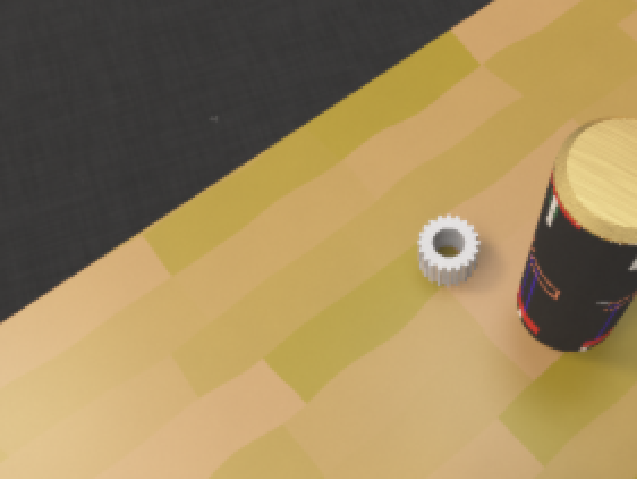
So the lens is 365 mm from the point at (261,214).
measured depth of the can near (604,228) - 209 mm
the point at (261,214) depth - 365 mm
